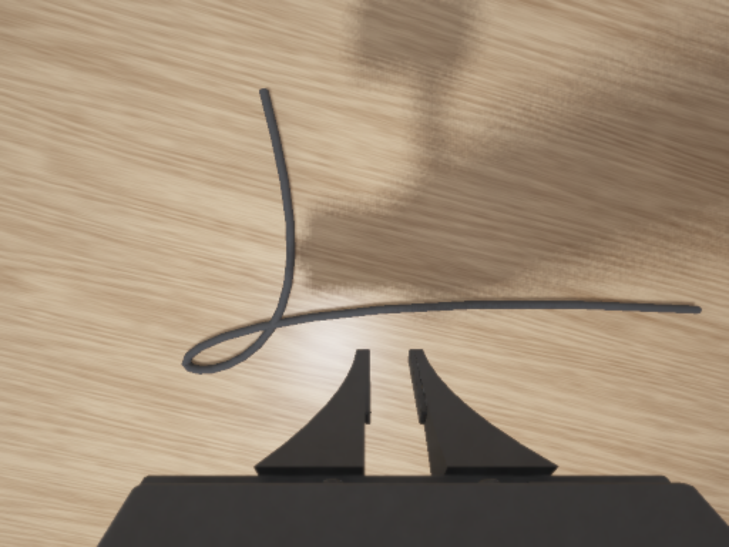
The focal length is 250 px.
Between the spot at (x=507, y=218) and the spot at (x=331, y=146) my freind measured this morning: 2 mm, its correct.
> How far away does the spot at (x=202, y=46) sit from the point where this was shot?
~150 mm
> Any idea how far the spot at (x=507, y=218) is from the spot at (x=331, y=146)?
Roughly 124 mm. The 2 mm figure must have the wrong number or unit.
